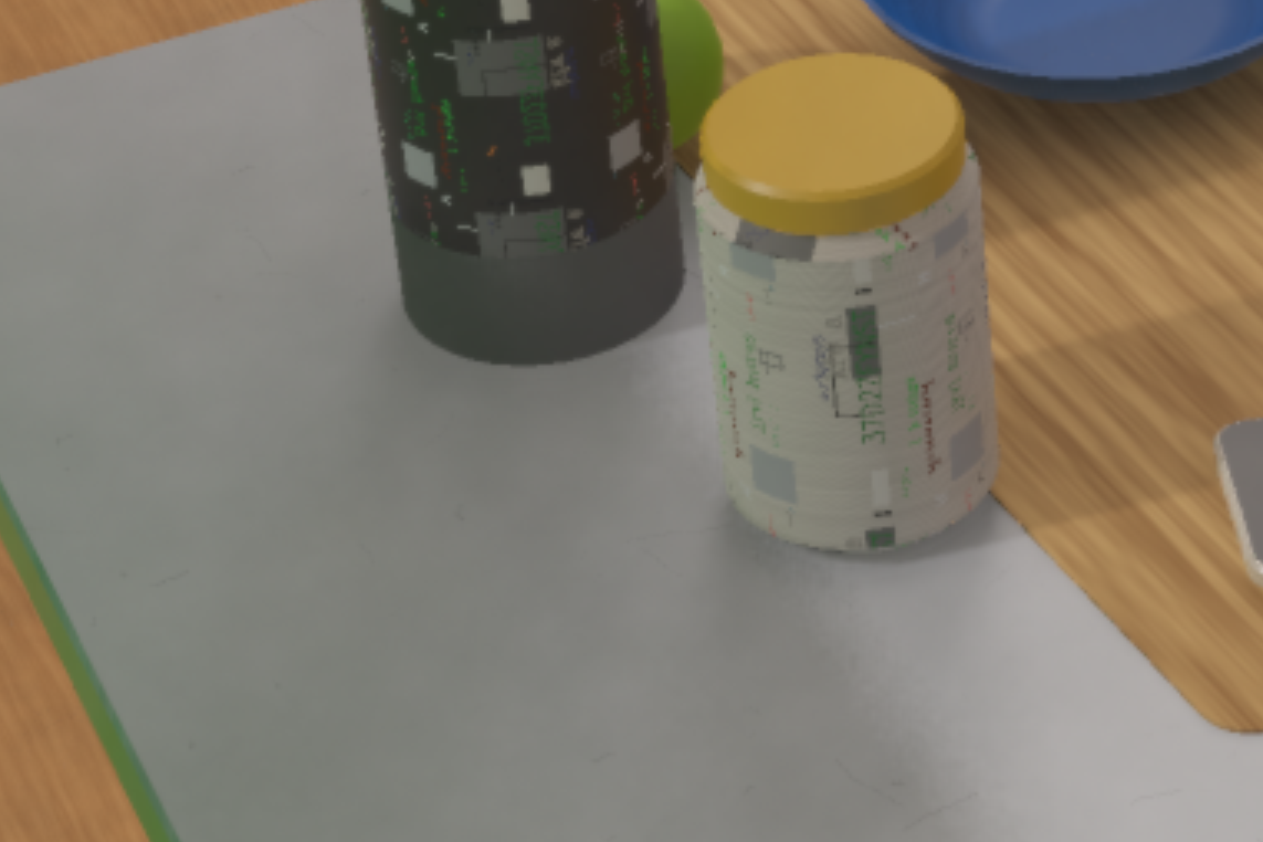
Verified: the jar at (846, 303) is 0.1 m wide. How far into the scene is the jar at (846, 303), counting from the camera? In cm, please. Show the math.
Real size = 10.0 cm, as given
Edges: (707, 318), (987, 288)
Size in the image = √((987 − 707)² + (318 − 288)²) = 282 px
Focal length ≈ 5560 px
Depth = focal length × real size ÷ size in the image = 5560 × 10.0 ÷ 282 = 197.2 cm
